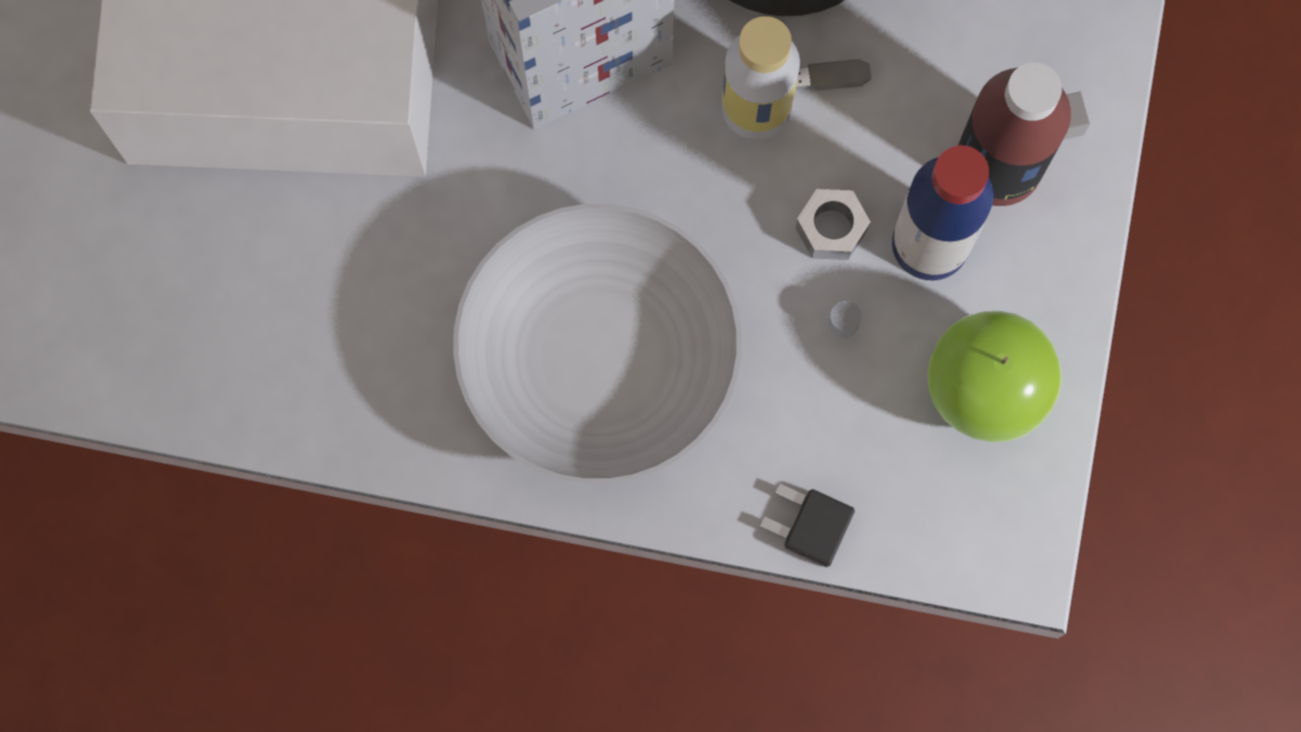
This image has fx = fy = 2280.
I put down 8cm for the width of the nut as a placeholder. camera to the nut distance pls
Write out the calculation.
Physical span ≈ 4.3 cm
Opposite edges: (796, 223), (868, 226)
Span in the image = √((868 − 796)² + (226 − 223)²) = 72 px
Depth = focal length × physical span ÷ span in the image = 2280 × 4.3 ÷ 72 = 136.2 cm
